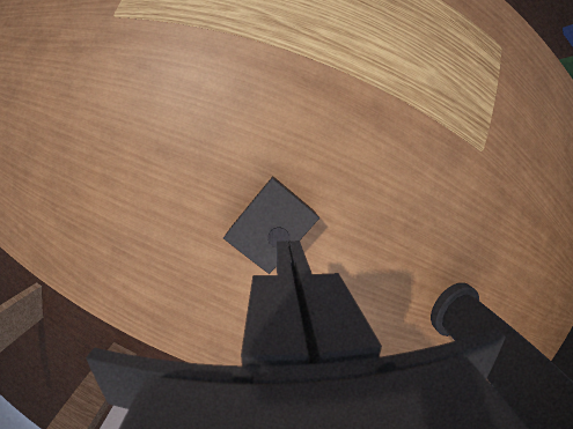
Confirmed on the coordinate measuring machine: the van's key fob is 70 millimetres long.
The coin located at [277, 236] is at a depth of 274 millimetres.
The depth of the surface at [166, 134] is 291 millimetres.
